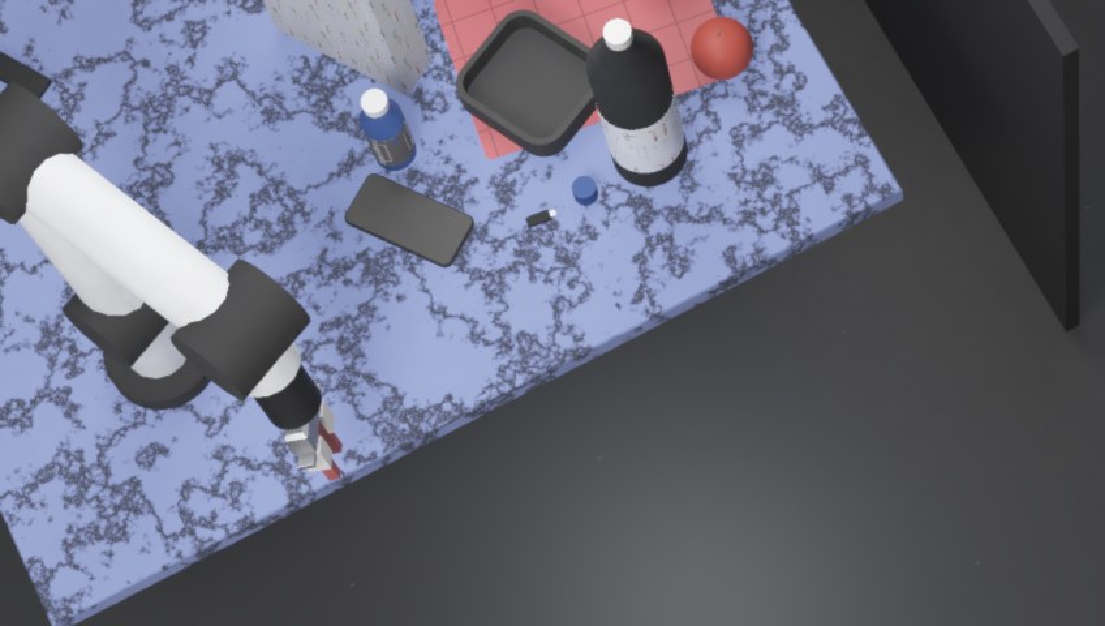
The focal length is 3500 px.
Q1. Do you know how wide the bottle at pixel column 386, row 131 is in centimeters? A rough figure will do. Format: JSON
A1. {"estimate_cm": 5}

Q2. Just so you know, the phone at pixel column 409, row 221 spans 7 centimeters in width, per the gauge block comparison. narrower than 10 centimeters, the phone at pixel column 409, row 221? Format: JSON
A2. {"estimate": true}

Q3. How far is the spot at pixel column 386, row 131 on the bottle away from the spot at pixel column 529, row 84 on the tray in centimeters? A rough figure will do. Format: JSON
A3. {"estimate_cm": 21}

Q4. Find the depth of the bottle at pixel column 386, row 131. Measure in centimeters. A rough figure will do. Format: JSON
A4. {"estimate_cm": 420}

